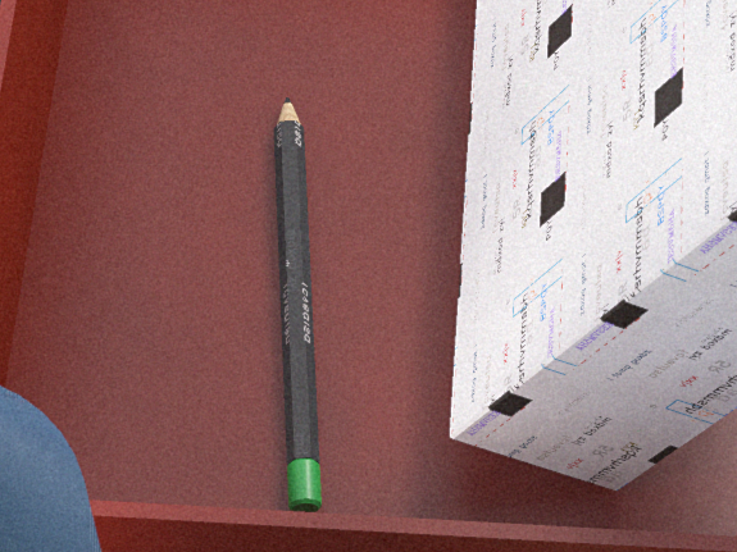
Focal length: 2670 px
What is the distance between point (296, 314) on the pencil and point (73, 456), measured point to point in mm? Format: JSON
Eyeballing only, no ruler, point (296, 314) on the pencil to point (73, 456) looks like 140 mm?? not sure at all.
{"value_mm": 228}

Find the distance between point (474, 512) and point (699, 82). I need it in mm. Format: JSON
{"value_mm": 159}

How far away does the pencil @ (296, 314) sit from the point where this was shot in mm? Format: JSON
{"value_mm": 804}

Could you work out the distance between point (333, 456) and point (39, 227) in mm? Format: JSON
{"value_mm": 123}

